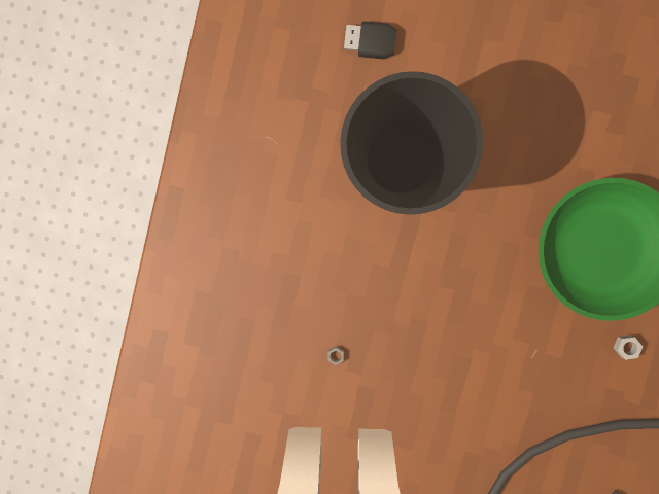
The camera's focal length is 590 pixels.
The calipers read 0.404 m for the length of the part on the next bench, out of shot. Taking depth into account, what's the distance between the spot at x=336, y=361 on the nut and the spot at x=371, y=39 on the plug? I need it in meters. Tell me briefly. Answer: It's about 0.197 m.
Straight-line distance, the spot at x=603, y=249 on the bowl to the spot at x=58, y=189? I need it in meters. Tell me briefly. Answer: Close to 1.025 m.
